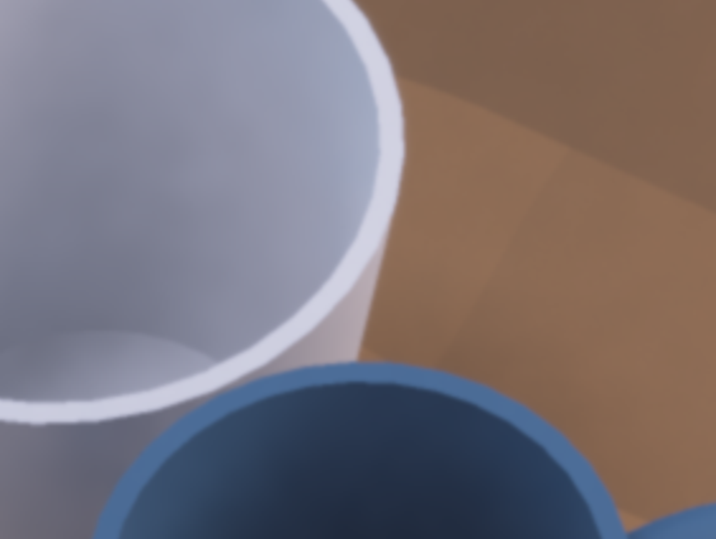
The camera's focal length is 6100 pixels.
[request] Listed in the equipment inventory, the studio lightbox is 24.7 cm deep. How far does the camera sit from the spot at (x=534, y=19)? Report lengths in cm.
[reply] 90.4 cm or so.
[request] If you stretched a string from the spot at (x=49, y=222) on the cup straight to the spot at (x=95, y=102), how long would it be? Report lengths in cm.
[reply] Approximately 2.3 cm.
